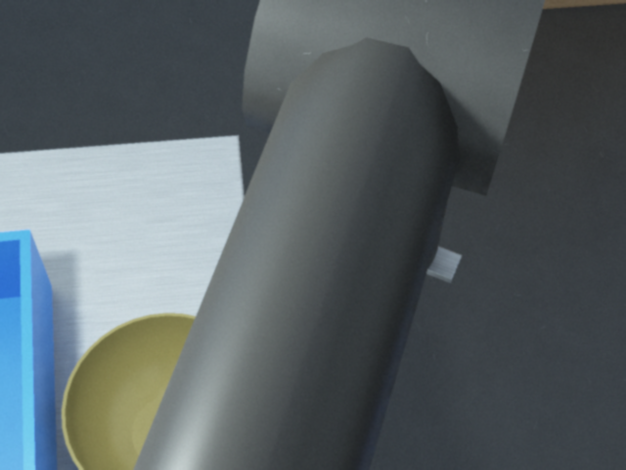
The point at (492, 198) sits 227 cm from the camera.
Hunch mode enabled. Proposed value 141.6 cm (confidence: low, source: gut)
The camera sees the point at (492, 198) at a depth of 227 cm.
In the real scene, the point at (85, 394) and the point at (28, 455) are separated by 11.8 cm, point to point.
